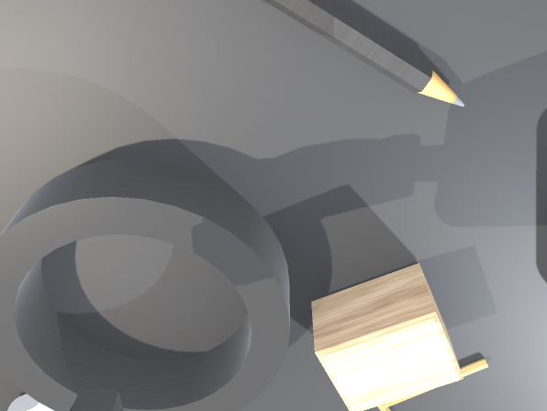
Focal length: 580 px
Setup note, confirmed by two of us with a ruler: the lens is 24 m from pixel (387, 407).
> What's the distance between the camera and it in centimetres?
I think there's been a mix-up: it looks like 24.2 cm, not 24 m.
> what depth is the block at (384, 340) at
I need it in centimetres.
18.7 cm
